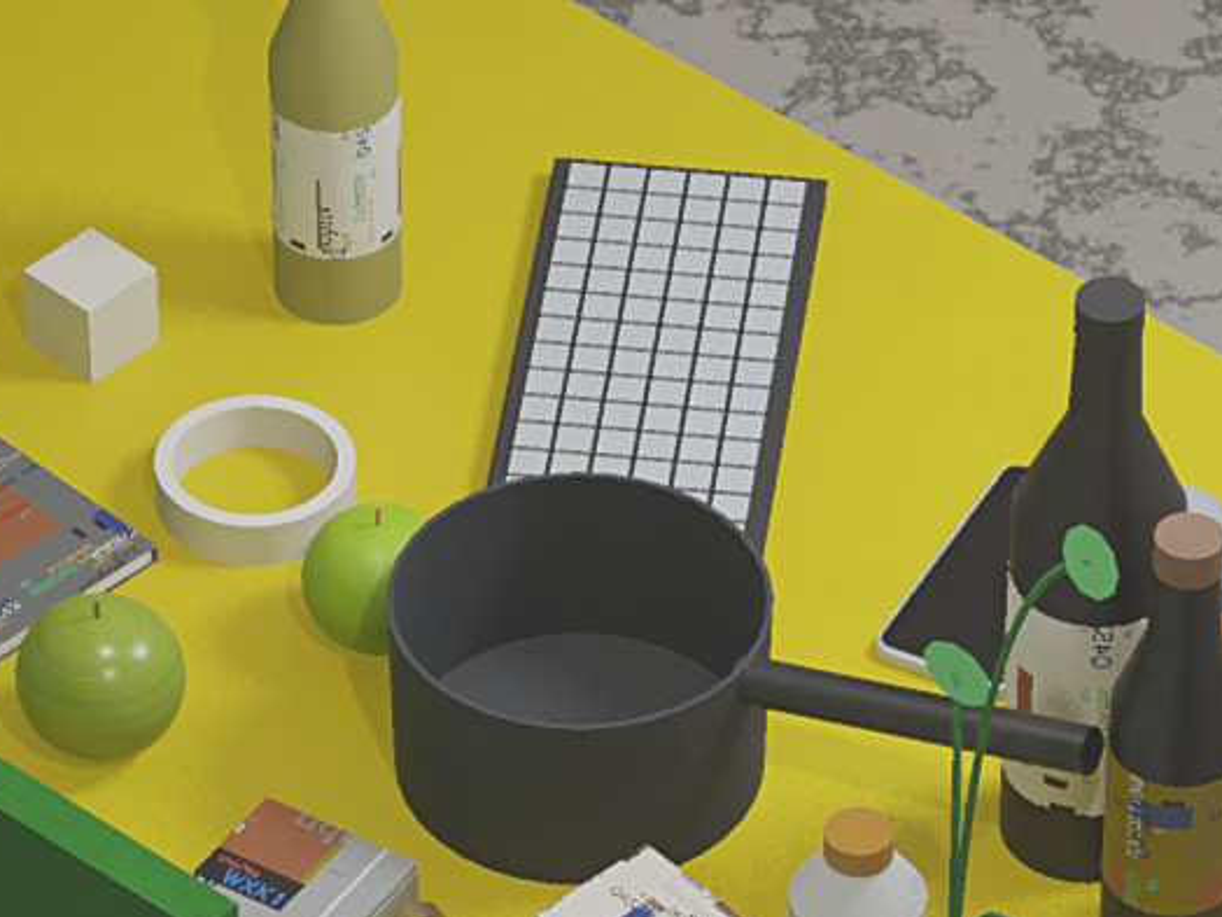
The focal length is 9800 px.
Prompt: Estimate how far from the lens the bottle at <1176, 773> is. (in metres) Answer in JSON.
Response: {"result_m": 4.17}

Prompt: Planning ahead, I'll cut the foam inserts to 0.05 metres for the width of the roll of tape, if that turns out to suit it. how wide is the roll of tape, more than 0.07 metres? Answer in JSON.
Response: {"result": true}

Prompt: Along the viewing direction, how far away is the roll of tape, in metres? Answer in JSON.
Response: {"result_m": 4.5}

